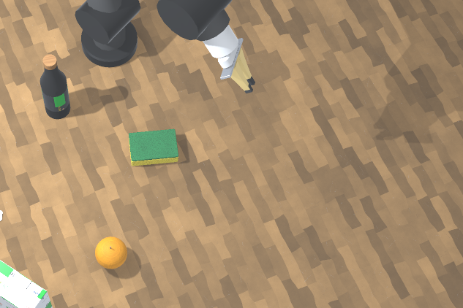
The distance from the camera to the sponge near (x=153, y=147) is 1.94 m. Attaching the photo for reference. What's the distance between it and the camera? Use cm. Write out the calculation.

Distance from the camera ≈ 194.0 cm, as given
There's nothing to calculate: the depth is 194.0 cm.
